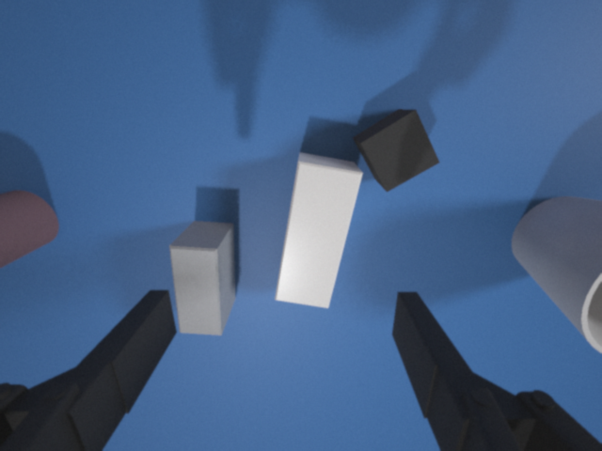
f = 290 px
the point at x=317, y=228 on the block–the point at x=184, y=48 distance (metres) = 0.146
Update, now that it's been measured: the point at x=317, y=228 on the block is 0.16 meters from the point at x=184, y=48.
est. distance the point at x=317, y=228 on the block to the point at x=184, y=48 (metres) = 0.16
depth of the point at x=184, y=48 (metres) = 0.21
